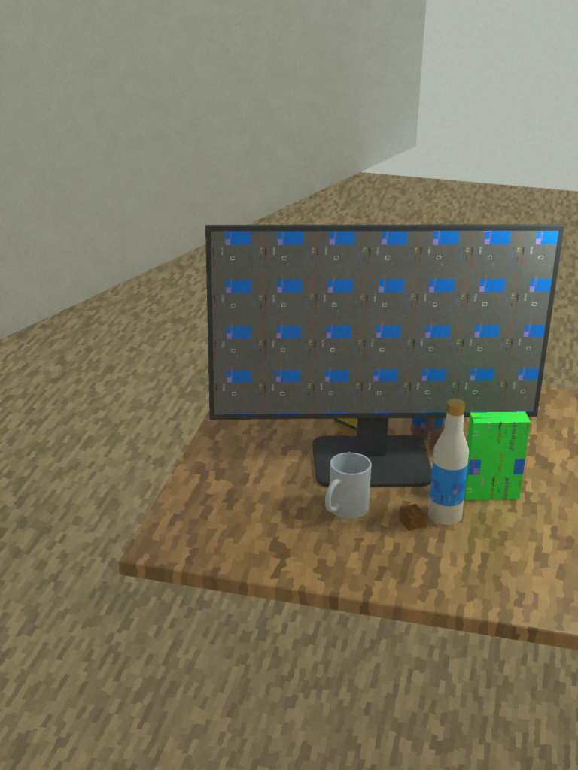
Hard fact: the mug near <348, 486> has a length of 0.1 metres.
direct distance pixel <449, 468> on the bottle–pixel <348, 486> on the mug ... 0.15 metres
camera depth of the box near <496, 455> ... 1.72 metres
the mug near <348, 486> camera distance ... 1.68 metres
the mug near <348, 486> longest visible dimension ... 0.1 metres
